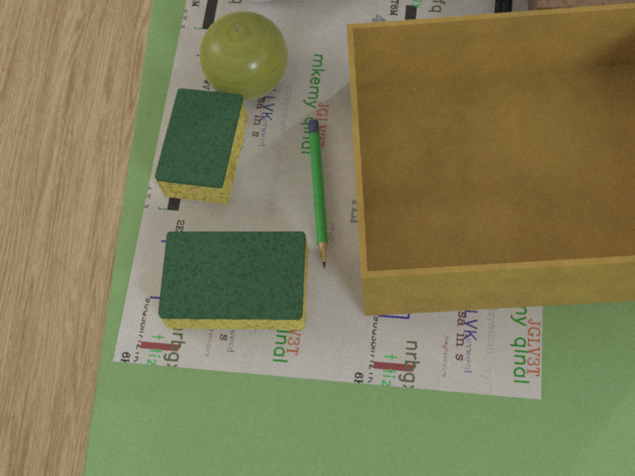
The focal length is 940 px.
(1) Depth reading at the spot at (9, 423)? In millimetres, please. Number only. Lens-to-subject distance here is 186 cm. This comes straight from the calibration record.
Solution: 1860
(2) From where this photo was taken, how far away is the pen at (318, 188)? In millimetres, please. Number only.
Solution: 977
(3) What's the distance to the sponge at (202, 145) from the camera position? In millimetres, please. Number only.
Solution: 970
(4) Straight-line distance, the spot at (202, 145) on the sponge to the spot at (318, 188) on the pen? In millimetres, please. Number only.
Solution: 128
